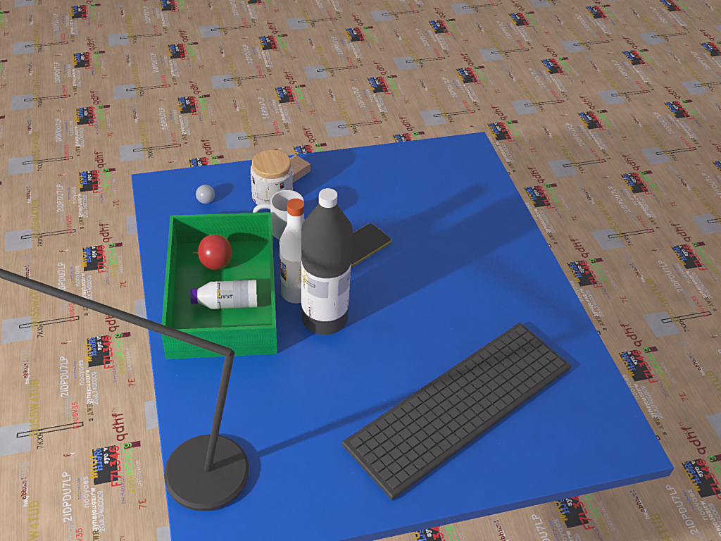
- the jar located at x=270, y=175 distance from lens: 1.76 m.
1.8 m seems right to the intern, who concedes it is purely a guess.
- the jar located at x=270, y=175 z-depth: 1.76 m.
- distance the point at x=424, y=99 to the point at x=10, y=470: 2.06 m.
